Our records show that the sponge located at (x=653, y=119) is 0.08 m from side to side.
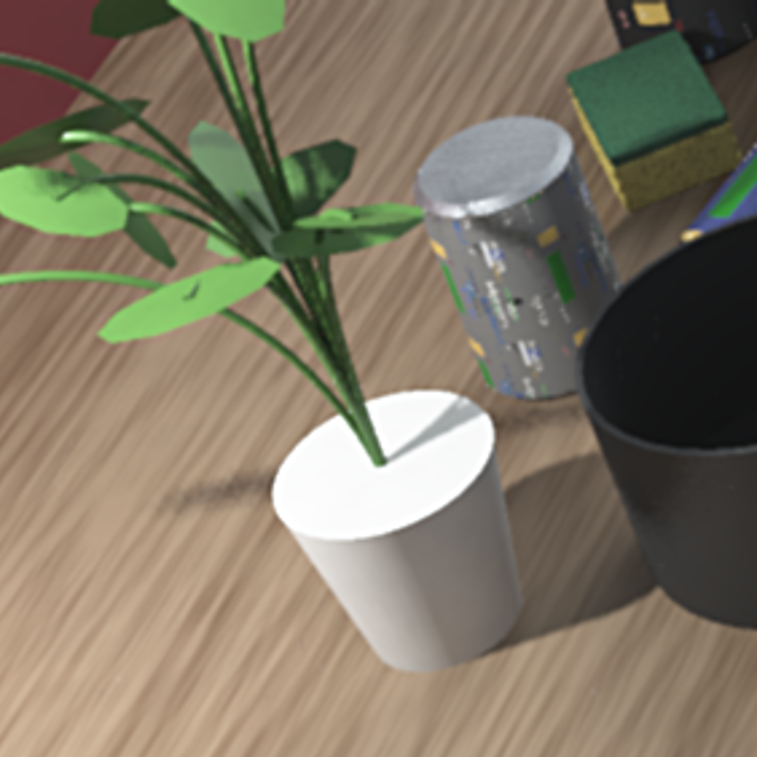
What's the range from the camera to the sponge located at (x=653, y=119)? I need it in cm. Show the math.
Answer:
Actual size = 8.0 cm, as given
Endpoints: (593, 145), (715, 95)
Apparent size = √((715 − 593)² + (145 − 95)²) = 132 px
Focal length ≈ 4070 px
Depth = focal length × actual size ÷ apparent size = 4070 × 8.0 ÷ 132 = 246.7 cm
